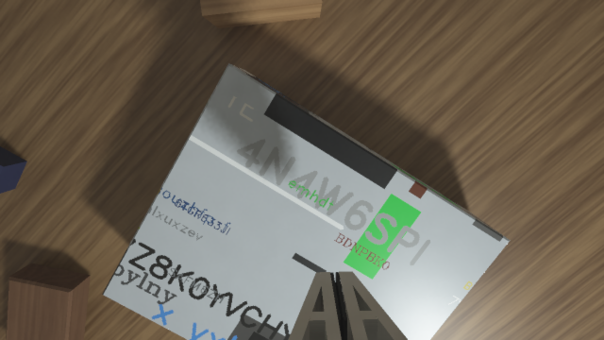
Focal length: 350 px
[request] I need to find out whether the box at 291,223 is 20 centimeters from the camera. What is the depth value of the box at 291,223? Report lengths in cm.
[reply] 15.8 centimeters
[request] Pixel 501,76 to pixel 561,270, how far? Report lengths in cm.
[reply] 12.2 centimeters
